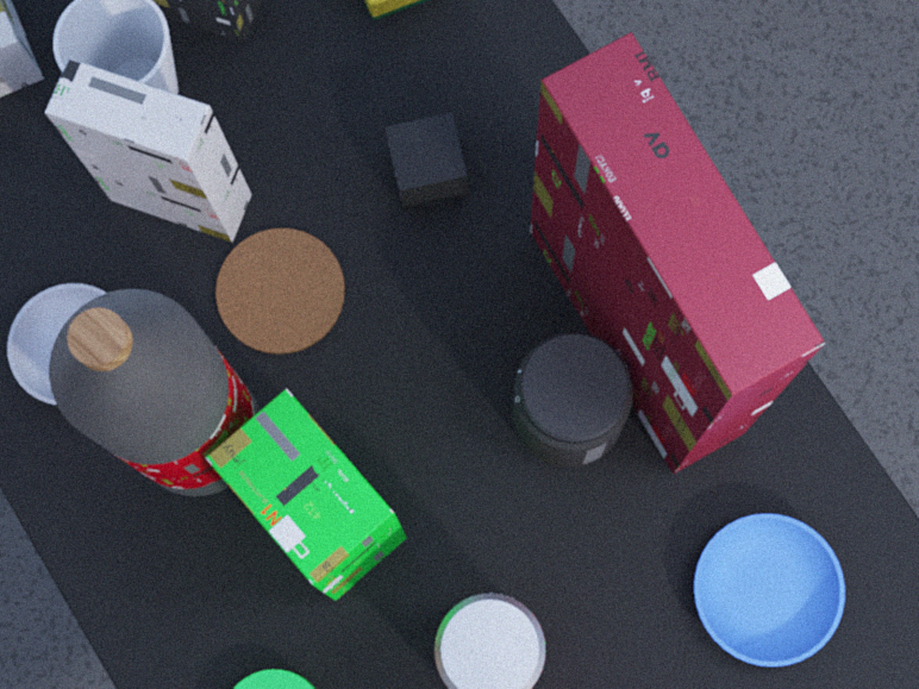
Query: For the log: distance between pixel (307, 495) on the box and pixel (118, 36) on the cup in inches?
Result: approximately 15.2 in
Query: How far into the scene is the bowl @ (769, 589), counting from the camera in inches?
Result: approximately 45.4 in
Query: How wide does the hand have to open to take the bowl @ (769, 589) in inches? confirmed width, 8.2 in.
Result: 8.2 in
